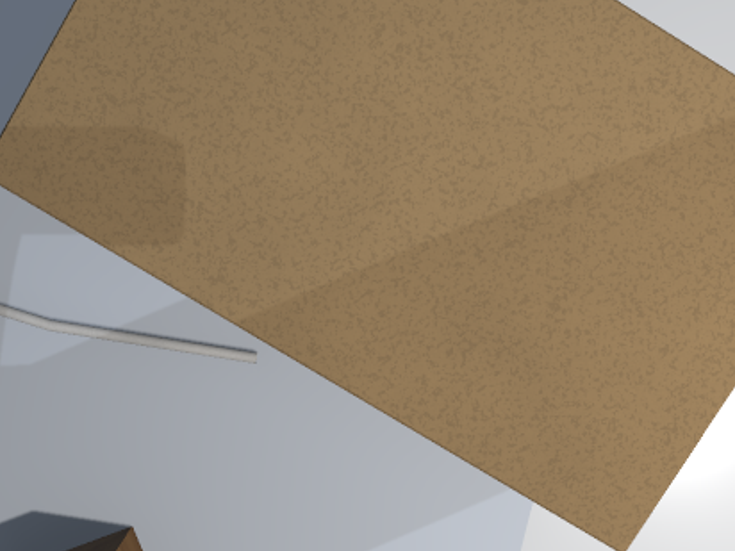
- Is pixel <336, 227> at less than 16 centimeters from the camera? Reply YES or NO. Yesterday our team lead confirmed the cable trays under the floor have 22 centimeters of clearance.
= NO
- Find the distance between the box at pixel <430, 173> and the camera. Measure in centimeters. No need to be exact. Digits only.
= 25
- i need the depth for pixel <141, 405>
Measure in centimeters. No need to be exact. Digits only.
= 35
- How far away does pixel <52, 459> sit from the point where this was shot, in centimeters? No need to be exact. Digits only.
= 35
